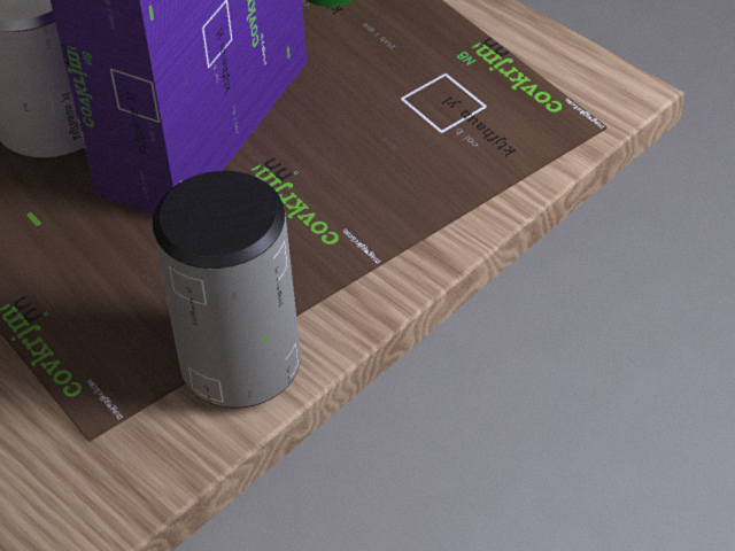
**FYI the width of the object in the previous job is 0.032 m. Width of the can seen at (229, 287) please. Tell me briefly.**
Just about 0.063 m.

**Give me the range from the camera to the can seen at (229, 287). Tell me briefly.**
Depth: 0.798 m.

